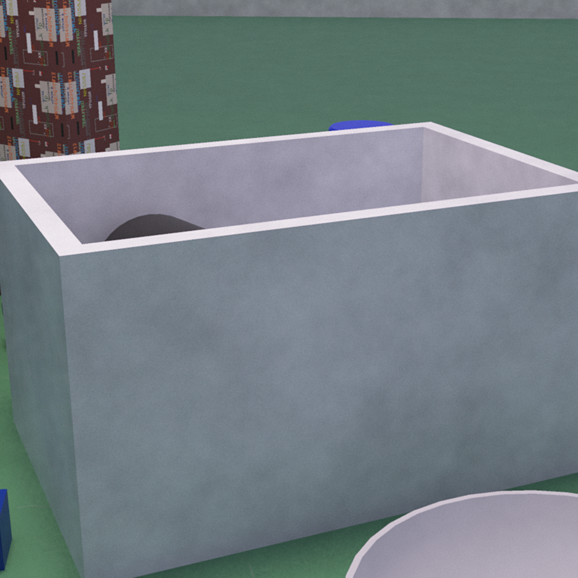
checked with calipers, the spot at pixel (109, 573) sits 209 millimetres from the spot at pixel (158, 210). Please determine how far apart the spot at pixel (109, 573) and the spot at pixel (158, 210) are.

209 millimetres

